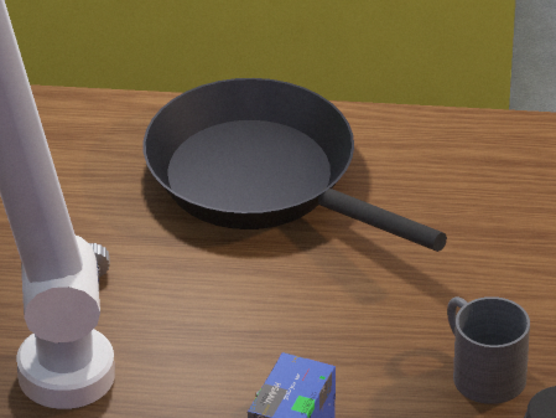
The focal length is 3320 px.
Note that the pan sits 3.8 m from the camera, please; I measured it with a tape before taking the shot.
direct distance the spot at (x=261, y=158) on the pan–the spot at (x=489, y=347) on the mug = 0.5 m.
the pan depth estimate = 3.8 m.
